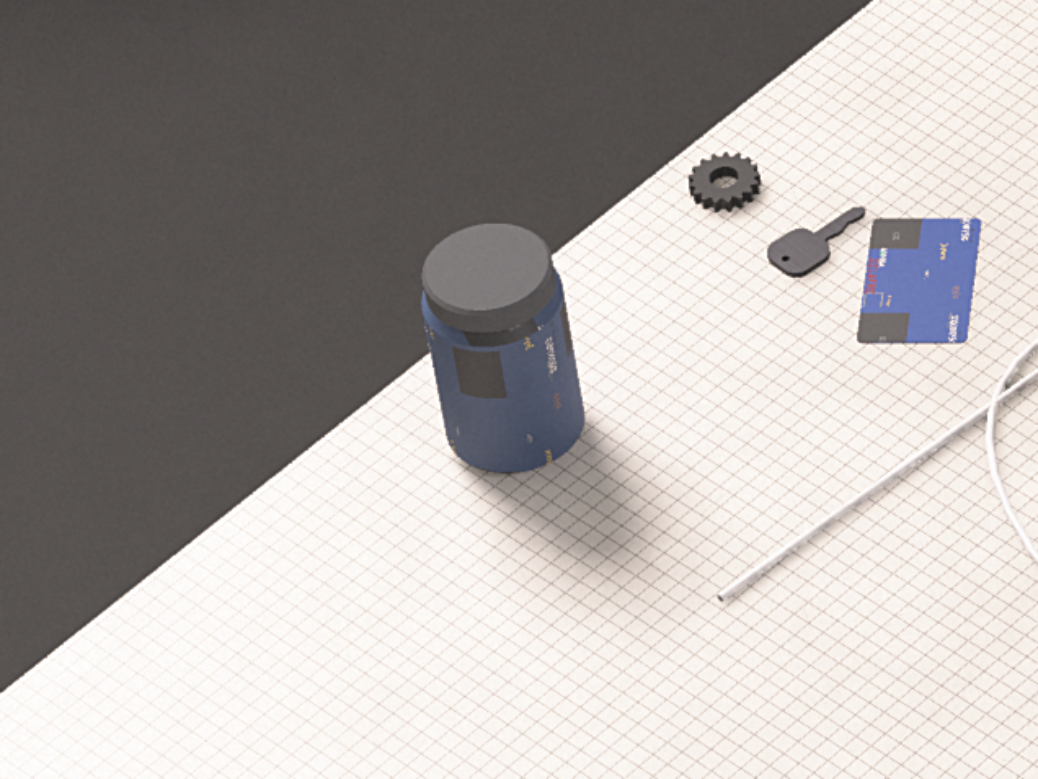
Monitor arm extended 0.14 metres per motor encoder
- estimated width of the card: 0.05 metres
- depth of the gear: 4.13 metres
